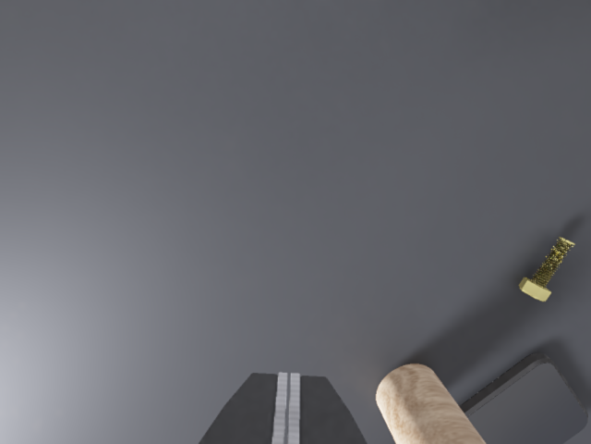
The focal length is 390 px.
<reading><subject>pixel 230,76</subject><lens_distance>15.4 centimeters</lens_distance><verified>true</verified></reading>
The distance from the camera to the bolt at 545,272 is 20.2 centimeters.
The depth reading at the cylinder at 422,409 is 18.9 centimeters.
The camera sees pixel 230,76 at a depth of 15.4 centimeters.
